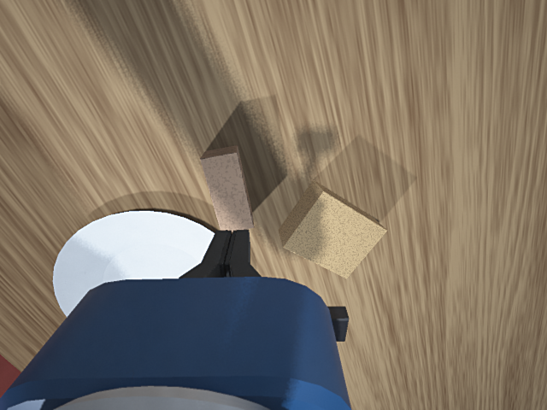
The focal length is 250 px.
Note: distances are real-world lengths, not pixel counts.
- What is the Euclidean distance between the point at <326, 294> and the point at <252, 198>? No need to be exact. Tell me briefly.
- Just about 21 cm.
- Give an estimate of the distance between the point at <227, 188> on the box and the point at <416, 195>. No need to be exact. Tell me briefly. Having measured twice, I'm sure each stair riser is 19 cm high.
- Approximately 27 cm.
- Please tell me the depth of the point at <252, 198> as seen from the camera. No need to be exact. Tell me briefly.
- 34 cm or so.
